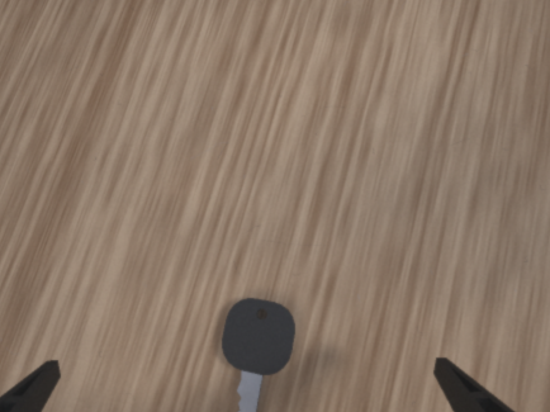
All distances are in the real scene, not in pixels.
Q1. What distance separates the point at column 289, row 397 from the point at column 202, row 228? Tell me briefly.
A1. Around 7.1 cm.

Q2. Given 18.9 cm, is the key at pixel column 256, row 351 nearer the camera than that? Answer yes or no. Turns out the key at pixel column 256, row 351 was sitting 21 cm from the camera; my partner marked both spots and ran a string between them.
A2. No.

